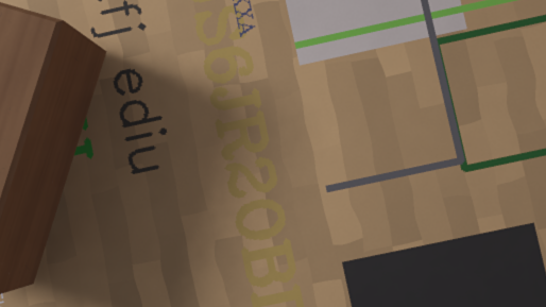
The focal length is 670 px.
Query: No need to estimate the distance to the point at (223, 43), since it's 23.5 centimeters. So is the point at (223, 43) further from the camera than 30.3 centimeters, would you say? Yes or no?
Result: No
